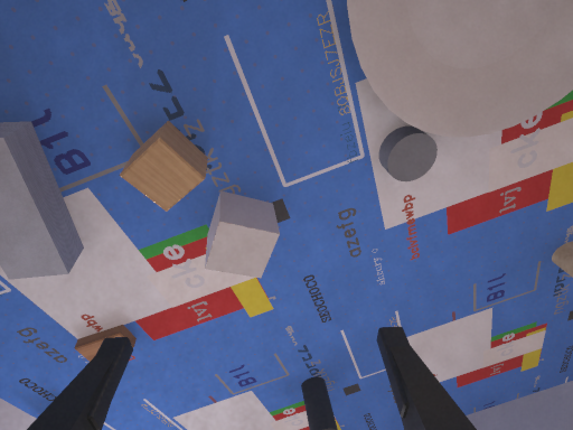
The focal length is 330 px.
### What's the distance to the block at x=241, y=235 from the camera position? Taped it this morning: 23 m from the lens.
Roughly 22.7 cm. The 23 m figure must have the wrong number or unit.

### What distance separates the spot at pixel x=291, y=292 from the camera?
32.7 cm

